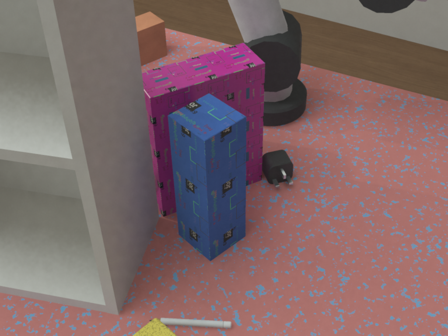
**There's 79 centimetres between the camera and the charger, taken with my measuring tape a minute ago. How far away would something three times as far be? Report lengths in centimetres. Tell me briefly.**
Going by the figure you gave, it's 237 centimetres.

